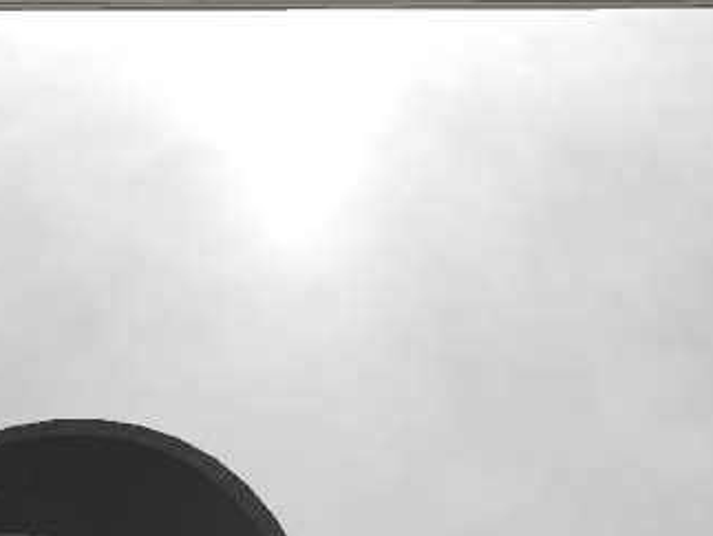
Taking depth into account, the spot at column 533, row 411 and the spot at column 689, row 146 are 15.5 centimetres apart.
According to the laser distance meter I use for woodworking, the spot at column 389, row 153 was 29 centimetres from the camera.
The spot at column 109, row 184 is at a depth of 27.1 centimetres.
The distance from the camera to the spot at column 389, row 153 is 29 centimetres.
